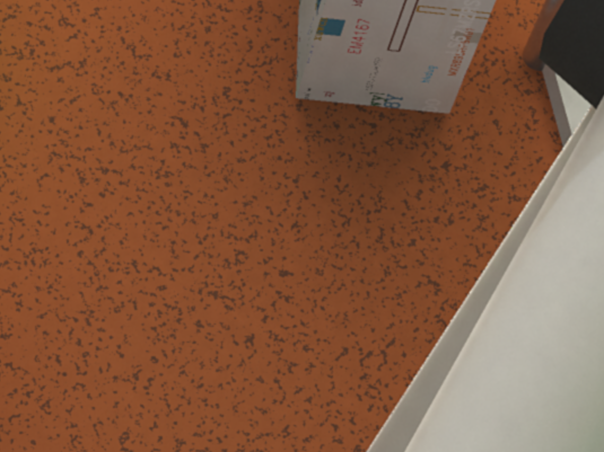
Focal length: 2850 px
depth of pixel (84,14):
122cm.
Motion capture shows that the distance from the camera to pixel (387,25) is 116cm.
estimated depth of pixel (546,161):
122cm.
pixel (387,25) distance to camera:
116cm.
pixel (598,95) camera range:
67cm.
